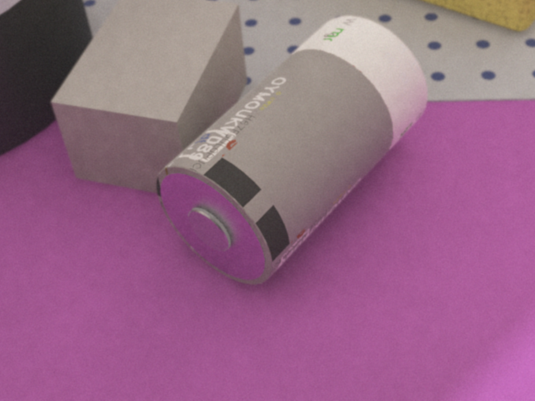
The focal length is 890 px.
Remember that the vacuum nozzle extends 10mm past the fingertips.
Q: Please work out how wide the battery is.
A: 32mm
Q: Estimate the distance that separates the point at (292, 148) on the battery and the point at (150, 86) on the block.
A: 43mm
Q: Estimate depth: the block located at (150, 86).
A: 211mm
